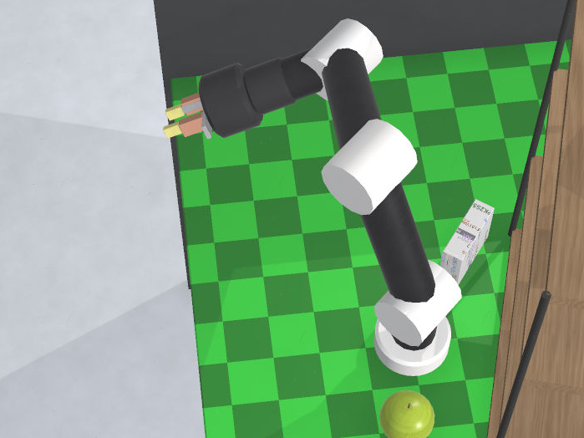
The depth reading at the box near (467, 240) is 1.85 m.
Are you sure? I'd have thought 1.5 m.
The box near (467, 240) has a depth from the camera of 1.85 m.
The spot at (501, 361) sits 1.83 m from the camera.
